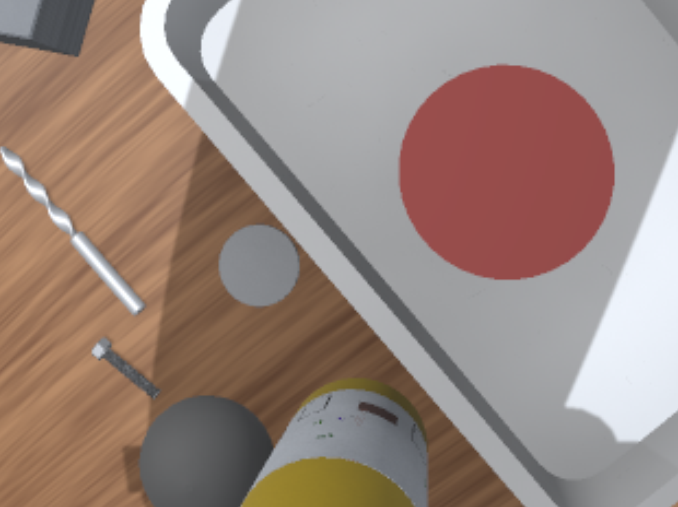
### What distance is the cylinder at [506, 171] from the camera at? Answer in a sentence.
Relative to the camera, the cylinder at [506, 171] sits at a depth of 19.7 cm.

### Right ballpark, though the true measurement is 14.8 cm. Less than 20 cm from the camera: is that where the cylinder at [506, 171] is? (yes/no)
Yes.

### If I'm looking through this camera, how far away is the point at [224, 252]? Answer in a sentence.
Measured from the camera, the point at [224, 252] is 18 cm away.

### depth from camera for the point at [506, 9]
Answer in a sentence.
Measured from the camera, the point at [506, 9] is 16.9 cm away.

